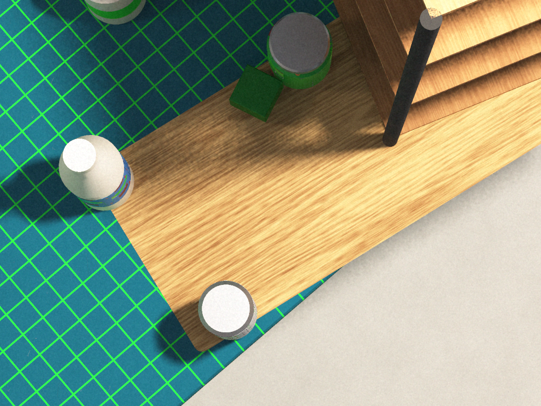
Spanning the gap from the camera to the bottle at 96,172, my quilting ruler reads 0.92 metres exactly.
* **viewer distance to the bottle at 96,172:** 0.92 metres
